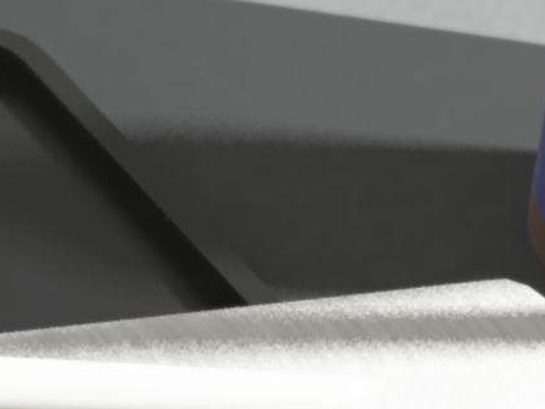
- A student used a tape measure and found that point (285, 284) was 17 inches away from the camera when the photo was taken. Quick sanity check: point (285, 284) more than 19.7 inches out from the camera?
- No
